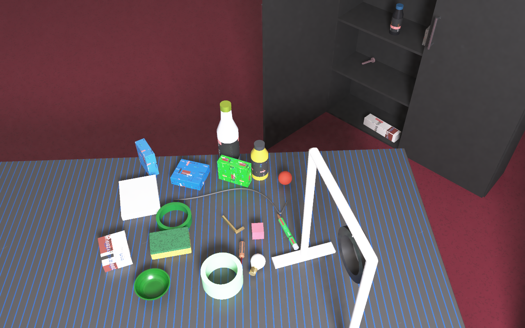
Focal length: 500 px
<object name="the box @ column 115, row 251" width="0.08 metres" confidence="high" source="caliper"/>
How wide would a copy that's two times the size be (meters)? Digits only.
0.16
